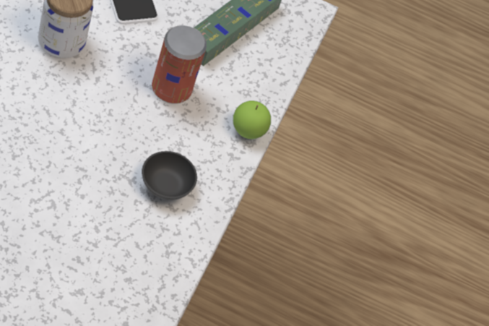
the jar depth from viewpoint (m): 2.11
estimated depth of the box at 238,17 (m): 2.25
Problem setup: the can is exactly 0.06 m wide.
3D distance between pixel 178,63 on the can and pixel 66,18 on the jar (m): 0.18
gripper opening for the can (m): 0.06
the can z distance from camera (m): 1.95
